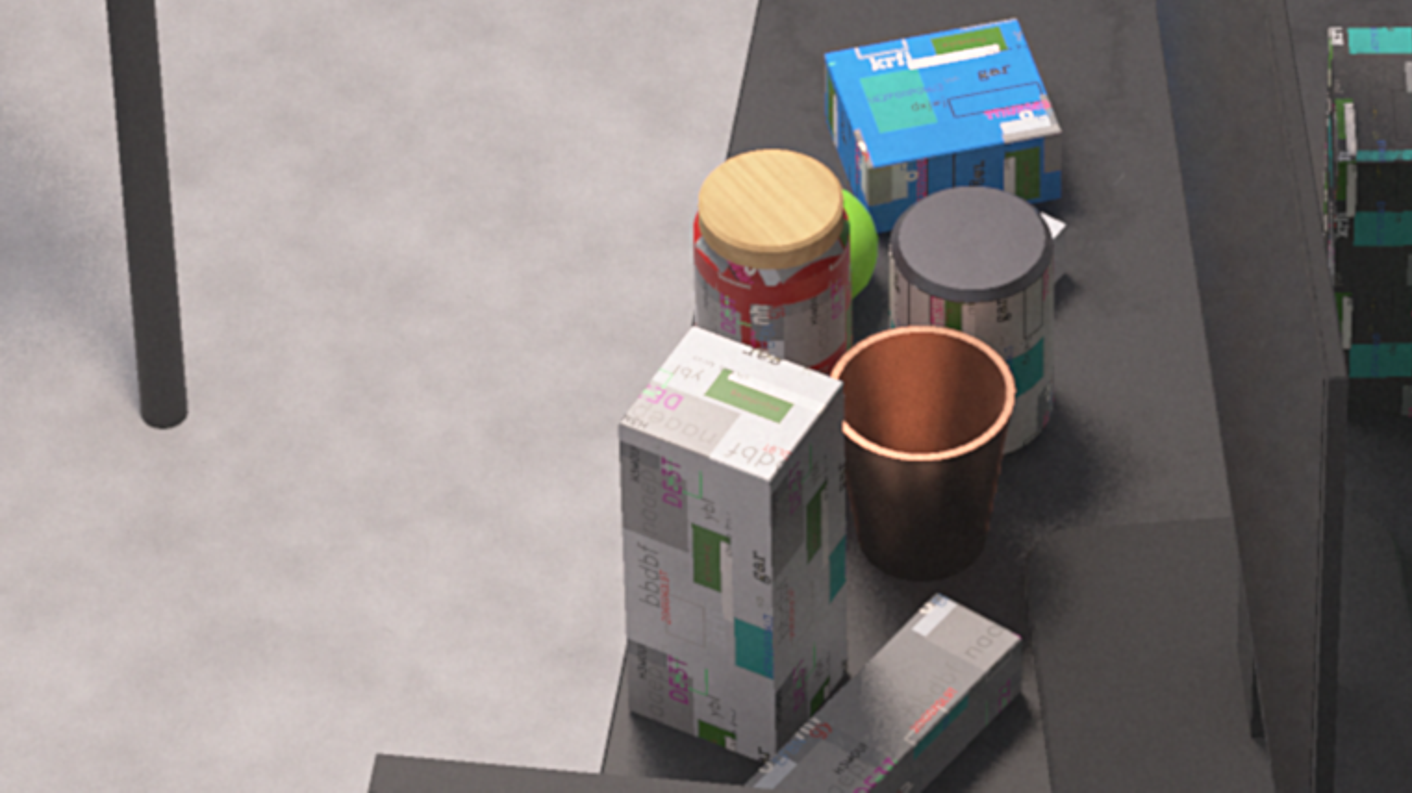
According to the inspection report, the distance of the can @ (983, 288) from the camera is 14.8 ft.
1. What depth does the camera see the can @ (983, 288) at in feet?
14.8
